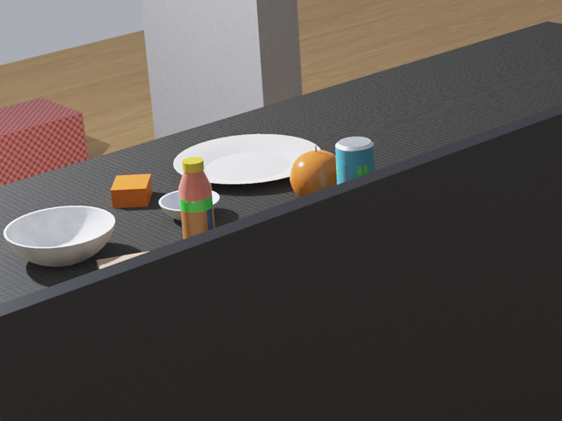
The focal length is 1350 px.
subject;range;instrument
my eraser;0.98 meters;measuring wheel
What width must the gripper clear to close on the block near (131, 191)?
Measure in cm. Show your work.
Distance from the camera ~ 207.5 cm
Endpoints: (110, 192), (152, 190)
Span in the image = sqrt((152 - 110)**2 + (192 - 190)**2) = 42 px
True span = distance from the camera * span in the image / focal length = 207.5 * 42 / 1350 = 6.5 cm
